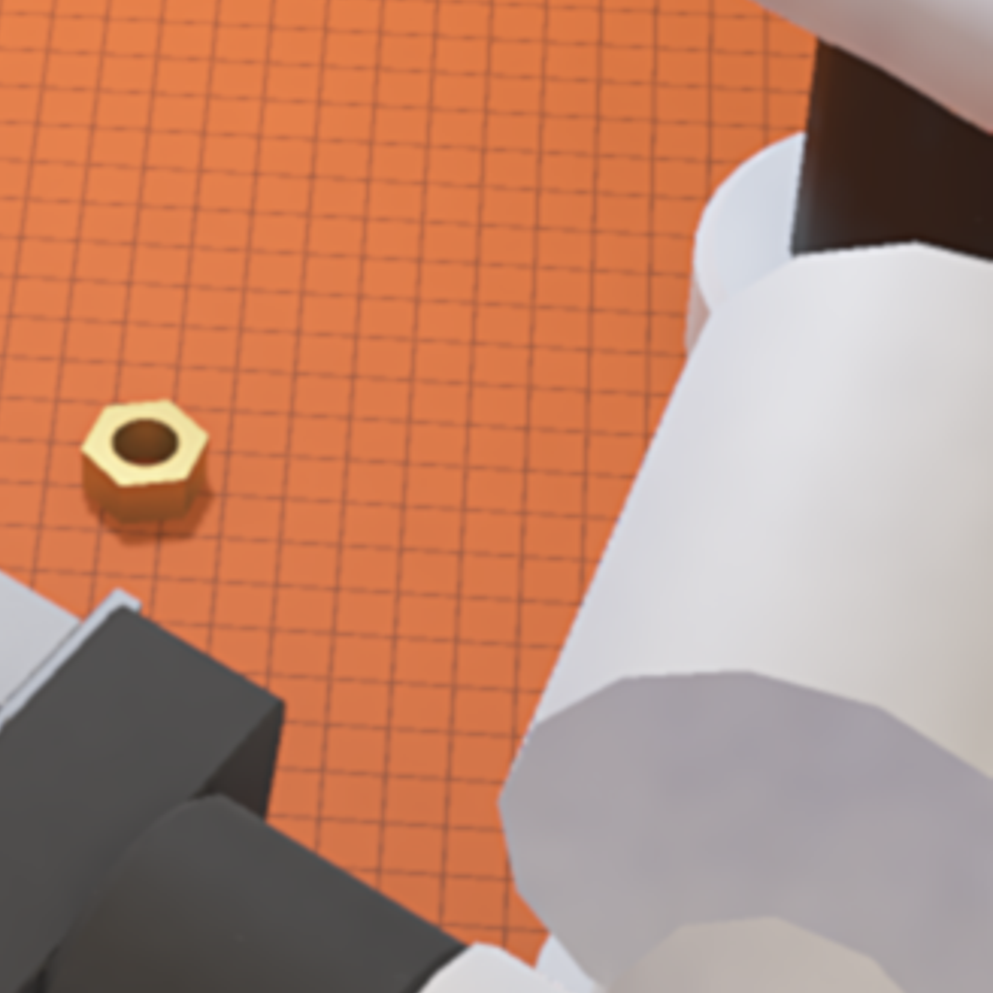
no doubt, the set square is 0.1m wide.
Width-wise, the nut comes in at 0.03m.
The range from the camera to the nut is 1.22m.
